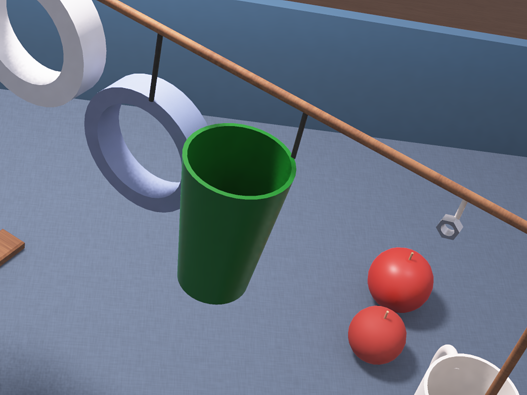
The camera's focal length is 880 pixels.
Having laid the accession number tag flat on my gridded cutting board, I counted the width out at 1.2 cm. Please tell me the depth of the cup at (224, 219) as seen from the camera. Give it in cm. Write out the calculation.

Physical span ≈ 6.2 cm
Edge pixels: (180, 212), (277, 216)
Apparent span = √((277 - 180)² + (216 - 212)²) = 97 px
Depth = focal length · physical span / apparent span = 880 · 6.2 / 97 = 56.2 cm
